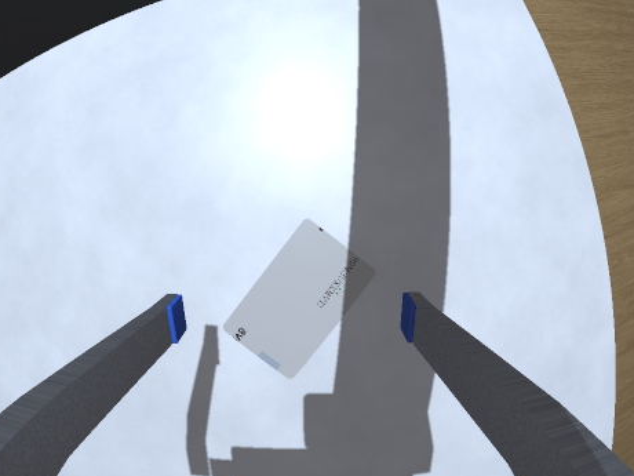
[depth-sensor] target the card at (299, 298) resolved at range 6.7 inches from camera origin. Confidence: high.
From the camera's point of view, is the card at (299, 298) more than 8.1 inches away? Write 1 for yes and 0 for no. 0
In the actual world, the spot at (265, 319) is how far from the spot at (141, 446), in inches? It comes to 4.3 inches.
